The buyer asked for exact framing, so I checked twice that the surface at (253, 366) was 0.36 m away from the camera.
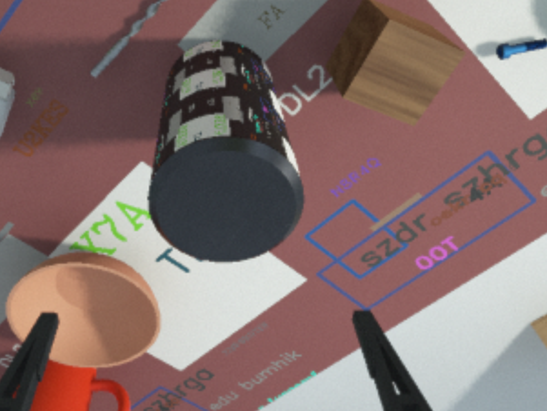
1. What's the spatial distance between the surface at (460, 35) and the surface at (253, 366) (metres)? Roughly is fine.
From the surface at (460, 35) to the surface at (253, 366) it is 0.25 m.
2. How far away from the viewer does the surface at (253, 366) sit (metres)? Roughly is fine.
Seen from the camera, the surface at (253, 366) lies at a depth of 0.36 m.
